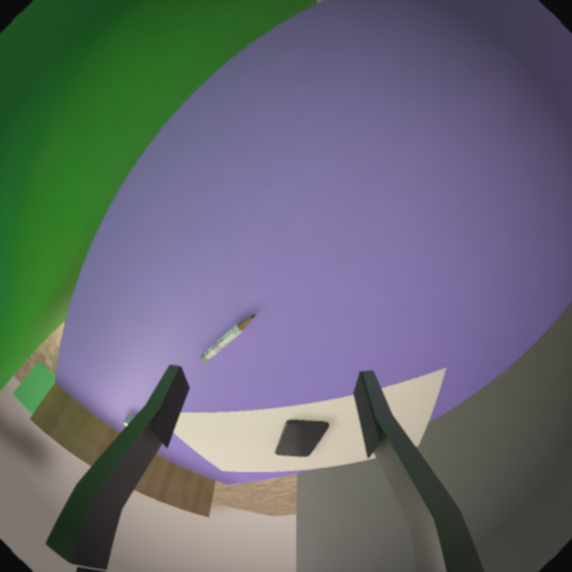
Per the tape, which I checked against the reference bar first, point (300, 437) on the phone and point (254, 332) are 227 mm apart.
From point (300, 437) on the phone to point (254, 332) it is 227 mm.
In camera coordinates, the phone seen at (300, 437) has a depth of 332 mm.
